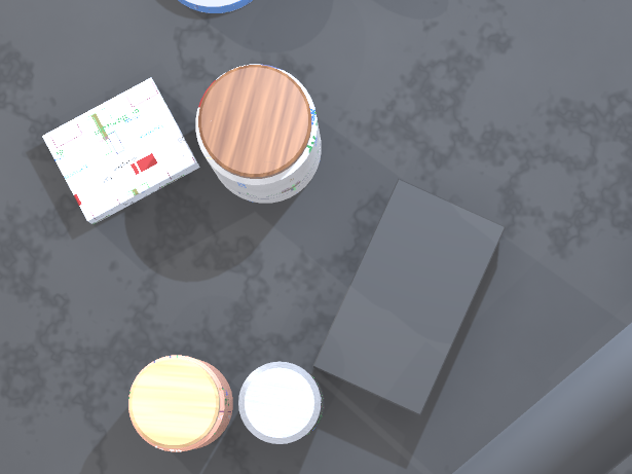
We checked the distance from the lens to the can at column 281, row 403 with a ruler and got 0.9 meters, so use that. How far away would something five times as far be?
4.5 meters
